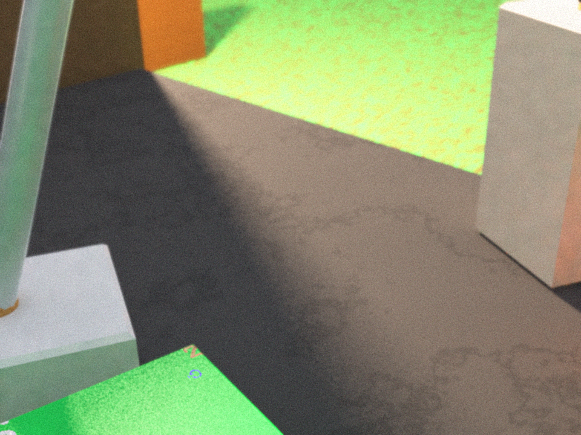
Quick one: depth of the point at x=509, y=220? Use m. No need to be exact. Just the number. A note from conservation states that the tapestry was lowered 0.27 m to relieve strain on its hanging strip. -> 0.33
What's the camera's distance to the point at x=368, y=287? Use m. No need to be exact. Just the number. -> 0.32
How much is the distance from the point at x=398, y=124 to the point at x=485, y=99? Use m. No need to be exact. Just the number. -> 0.38
